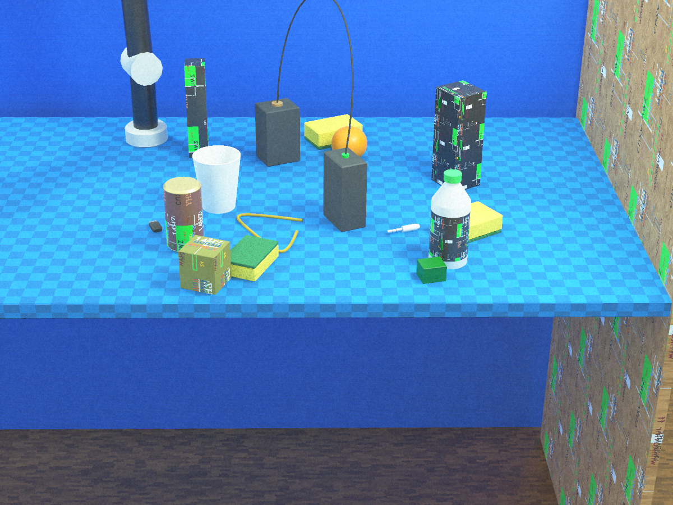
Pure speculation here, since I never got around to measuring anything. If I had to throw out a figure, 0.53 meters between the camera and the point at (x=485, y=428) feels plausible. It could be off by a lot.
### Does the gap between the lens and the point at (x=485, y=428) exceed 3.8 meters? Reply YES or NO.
NO

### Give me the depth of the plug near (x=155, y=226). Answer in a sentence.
The camera is 2.18 meters from the plug near (x=155, y=226).

